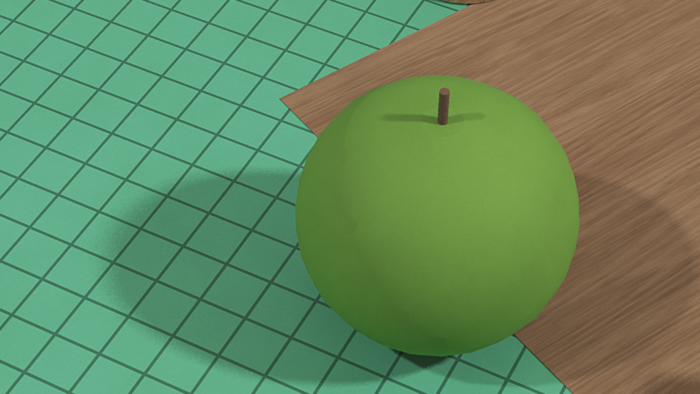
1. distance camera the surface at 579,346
16.5 inches.
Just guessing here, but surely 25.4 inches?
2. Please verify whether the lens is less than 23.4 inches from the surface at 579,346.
Yes.
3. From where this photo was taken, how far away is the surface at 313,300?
17 inches.
